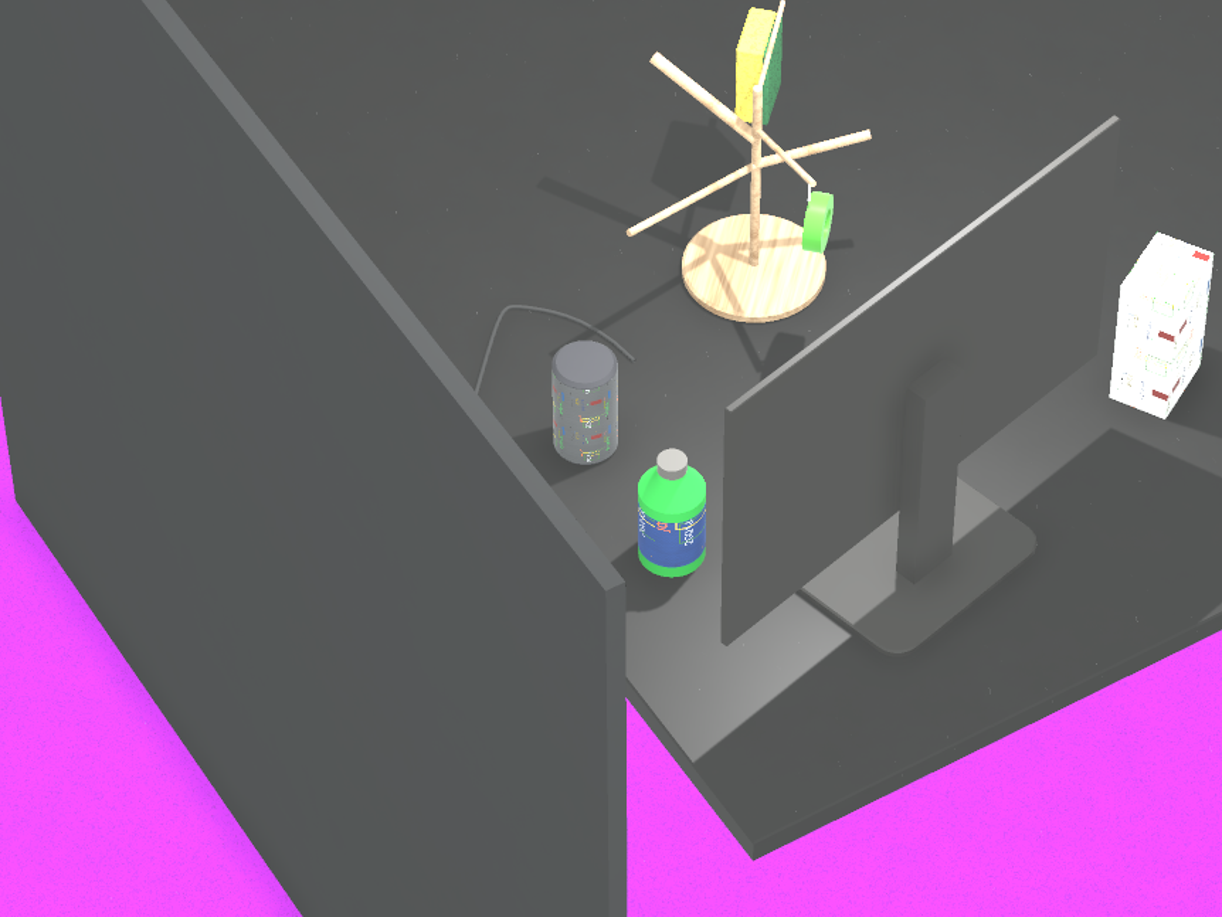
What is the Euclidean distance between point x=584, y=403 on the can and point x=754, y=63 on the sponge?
The distance from point x=584, y=403 on the can to point x=754, y=63 on the sponge is 0.4 m.
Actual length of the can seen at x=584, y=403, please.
The overall length of the can seen at x=584, y=403 works out to 0.13 m.
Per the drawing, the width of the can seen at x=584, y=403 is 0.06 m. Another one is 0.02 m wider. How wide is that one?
Going by the figure you gave, it's 0.08 m.
